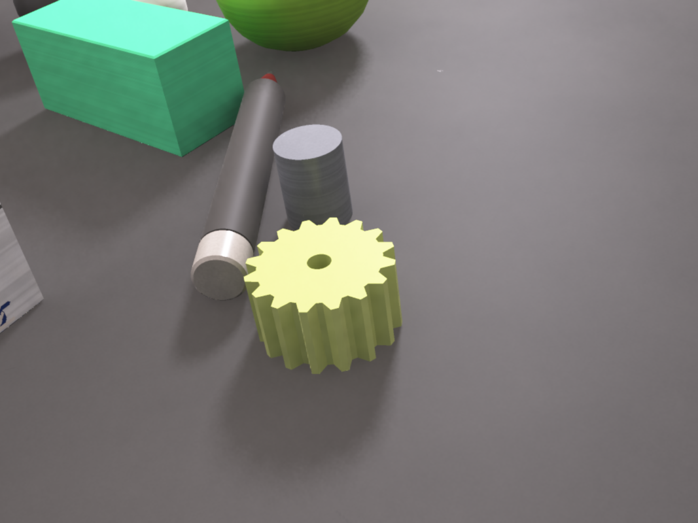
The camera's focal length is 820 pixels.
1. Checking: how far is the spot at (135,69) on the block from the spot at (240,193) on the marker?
84 mm
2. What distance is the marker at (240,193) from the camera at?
271 mm
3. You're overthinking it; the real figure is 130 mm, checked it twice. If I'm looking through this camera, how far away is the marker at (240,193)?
130 mm
